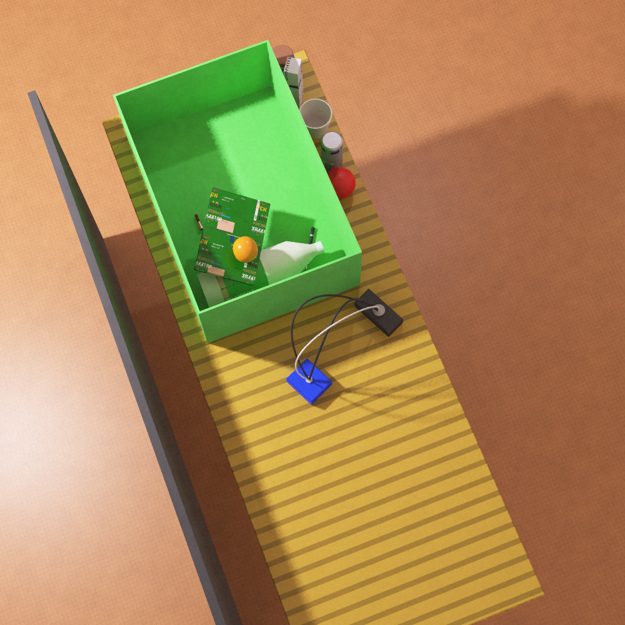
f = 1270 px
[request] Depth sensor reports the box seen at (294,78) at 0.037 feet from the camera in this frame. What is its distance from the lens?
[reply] 0.037 feet can't be right. It looks like about 10.2 feet.
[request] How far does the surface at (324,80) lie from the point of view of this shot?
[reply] Around 13.5 feet.
